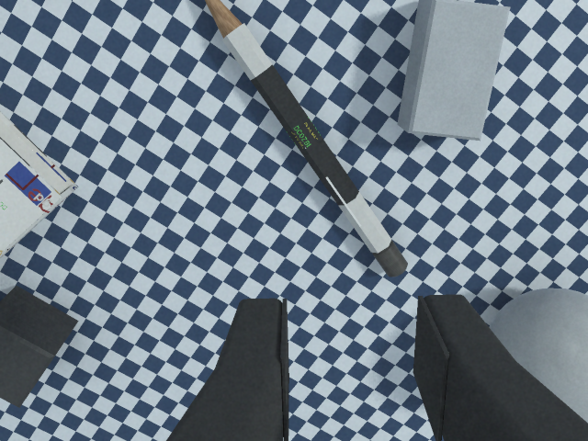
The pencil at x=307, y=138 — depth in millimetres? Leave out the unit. 210
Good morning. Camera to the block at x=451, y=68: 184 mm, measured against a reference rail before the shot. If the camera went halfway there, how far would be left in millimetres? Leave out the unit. 92
